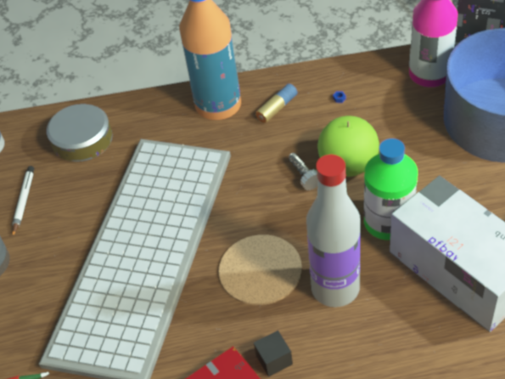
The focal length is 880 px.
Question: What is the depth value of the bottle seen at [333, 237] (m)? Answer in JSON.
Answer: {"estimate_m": 0.963}

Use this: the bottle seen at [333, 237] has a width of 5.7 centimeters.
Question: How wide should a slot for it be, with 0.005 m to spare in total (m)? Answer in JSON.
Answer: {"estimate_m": 0.062}

